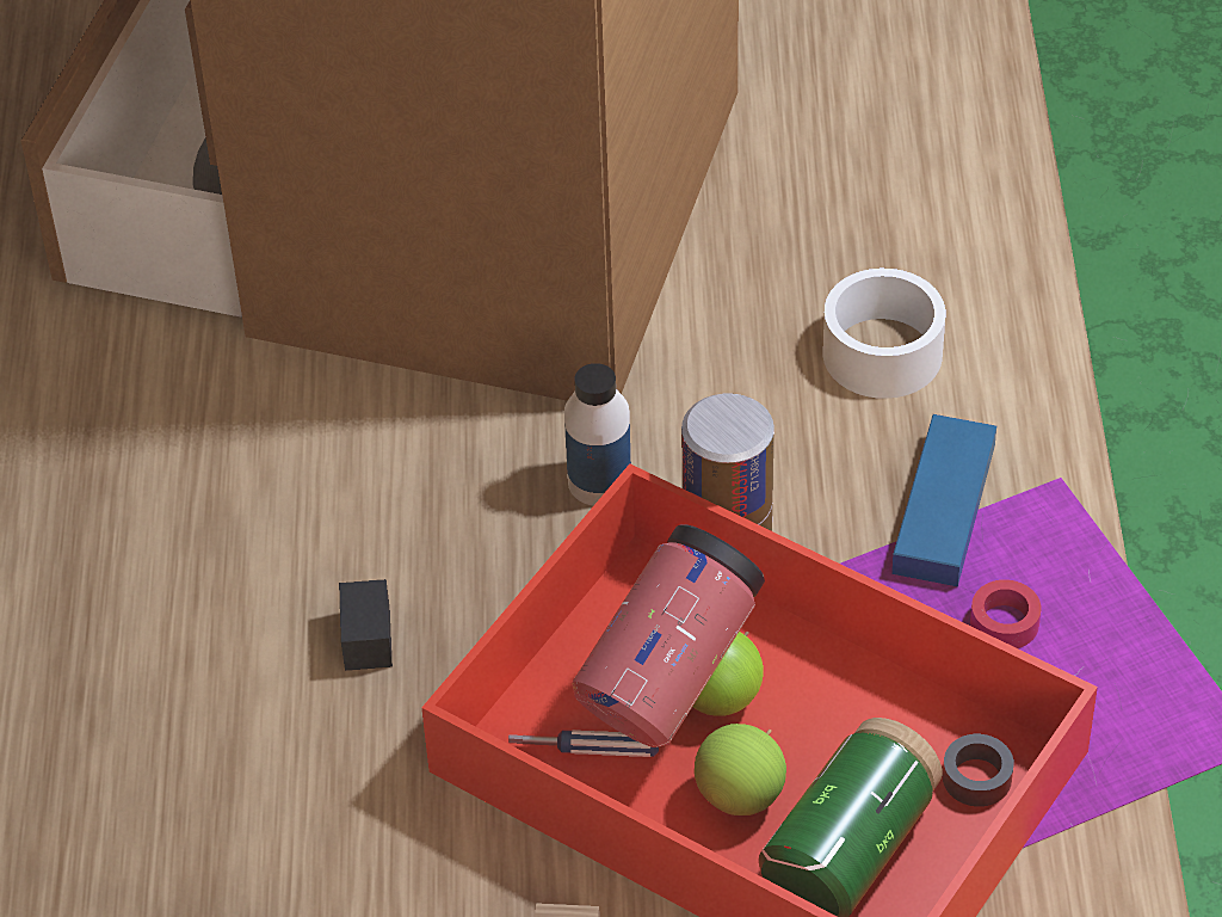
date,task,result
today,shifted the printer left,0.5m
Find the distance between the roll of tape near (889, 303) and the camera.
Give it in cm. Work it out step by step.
True size ≈ 9.1 cm
Edge pixels: (823, 331), (942, 335)
Size in the image = √((942 − 823)² + (335 − 331)²) = 119 px
Focal length ≈ 3200 px
Depth = focal length × true size ÷ size in the image = 3200 × 9.1 ÷ 119 = 244.7 cm
